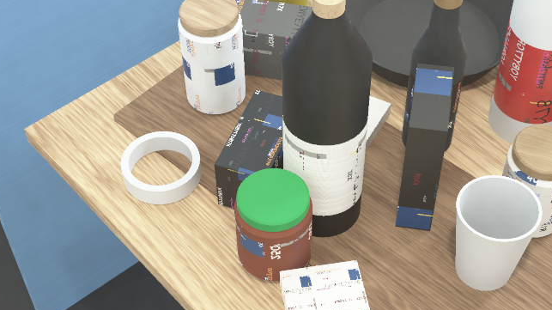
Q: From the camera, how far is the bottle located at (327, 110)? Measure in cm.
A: 93.7 centimetres
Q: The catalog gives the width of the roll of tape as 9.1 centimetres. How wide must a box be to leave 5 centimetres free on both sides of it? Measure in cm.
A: 19.1 centimetres
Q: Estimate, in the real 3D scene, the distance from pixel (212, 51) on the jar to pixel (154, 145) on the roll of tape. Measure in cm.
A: 13.7 centimetres
